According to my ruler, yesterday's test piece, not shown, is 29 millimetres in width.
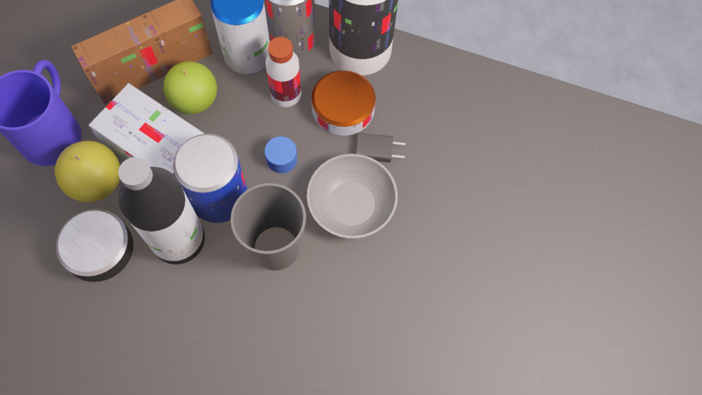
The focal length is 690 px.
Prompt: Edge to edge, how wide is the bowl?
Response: 113 millimetres

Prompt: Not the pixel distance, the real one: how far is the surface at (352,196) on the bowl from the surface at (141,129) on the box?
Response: 275 millimetres

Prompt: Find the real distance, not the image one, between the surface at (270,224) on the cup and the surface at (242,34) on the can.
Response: 241 millimetres

